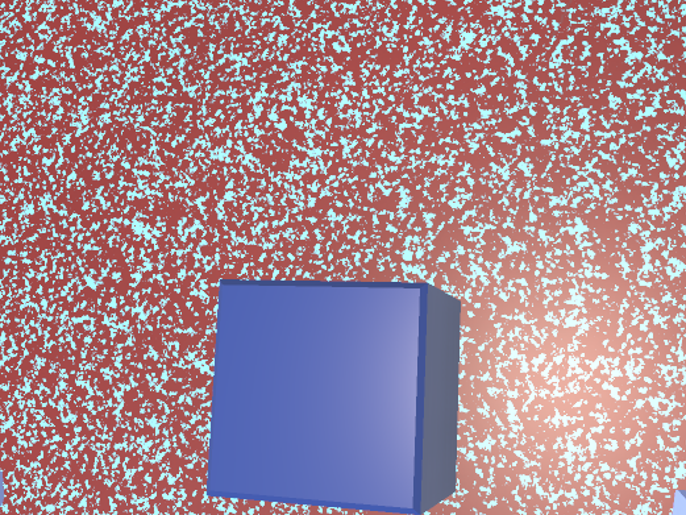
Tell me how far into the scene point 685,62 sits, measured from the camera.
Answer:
8.3 in
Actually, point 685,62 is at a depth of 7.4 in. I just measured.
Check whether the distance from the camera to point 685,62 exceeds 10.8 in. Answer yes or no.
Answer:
no
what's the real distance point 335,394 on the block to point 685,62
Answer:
3.9 in
